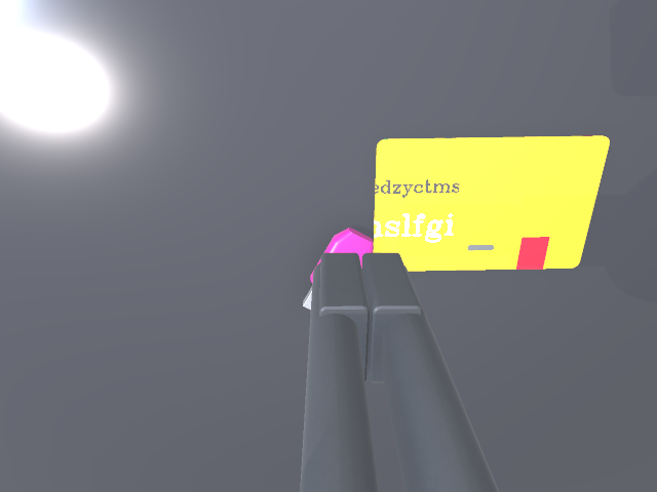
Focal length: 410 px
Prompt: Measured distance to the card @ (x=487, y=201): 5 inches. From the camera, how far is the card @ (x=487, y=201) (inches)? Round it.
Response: The camera is 5 inches from the card @ (x=487, y=201).

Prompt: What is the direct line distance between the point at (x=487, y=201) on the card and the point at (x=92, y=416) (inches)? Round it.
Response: Straight line: 7 inches.

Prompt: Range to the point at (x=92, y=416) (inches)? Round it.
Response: 6 inches.

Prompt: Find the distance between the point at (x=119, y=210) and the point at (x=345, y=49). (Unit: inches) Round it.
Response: I get 3 inches.

